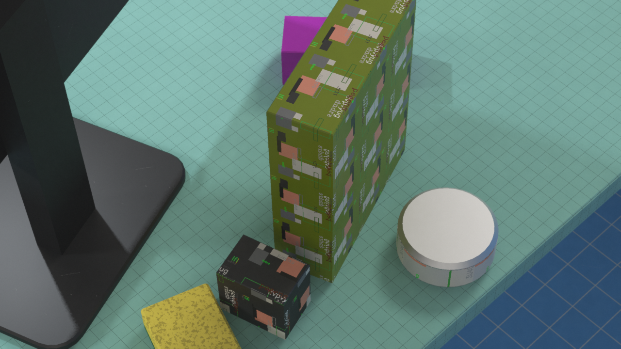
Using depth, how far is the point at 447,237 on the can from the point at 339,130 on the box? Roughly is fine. 7 in
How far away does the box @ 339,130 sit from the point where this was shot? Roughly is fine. 36 in
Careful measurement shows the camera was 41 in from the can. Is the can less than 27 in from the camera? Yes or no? no
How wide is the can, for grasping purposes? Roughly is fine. 3 in
